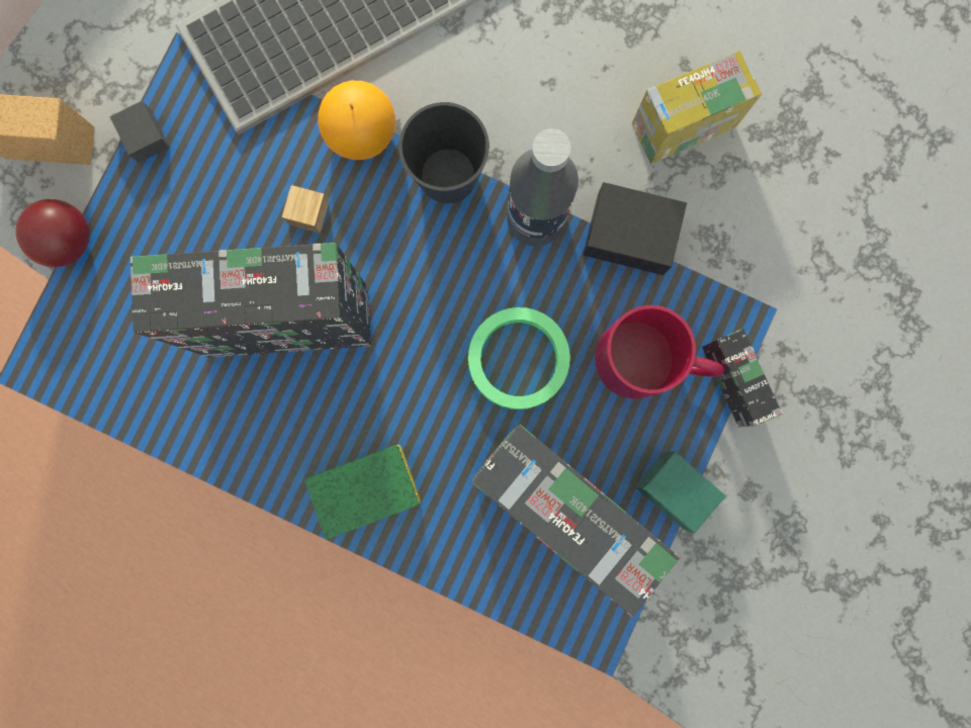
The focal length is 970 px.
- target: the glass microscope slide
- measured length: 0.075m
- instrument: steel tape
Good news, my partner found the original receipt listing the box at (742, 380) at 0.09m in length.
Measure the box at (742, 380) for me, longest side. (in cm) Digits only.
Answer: 9
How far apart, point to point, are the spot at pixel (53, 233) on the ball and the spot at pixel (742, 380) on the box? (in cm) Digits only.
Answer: 69.3
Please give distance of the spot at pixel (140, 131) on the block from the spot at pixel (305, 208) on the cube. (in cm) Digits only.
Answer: 19.2
